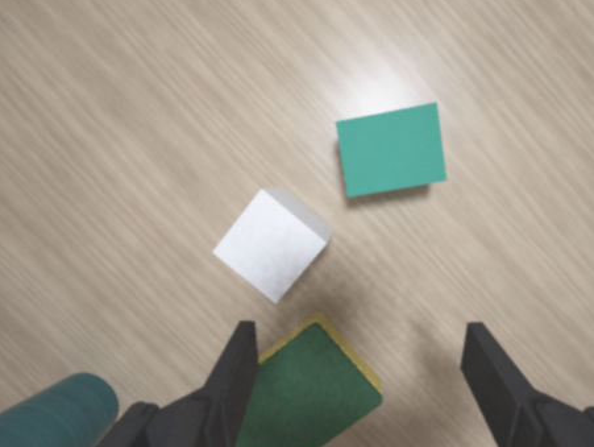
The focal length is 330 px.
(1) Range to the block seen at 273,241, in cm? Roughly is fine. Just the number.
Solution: 19
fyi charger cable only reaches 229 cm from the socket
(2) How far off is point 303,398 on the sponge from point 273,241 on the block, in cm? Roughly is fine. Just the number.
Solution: 12
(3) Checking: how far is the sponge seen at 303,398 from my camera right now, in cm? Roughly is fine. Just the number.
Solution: 23
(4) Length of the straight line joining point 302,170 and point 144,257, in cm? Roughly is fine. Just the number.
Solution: 14
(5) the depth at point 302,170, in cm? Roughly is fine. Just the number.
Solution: 23
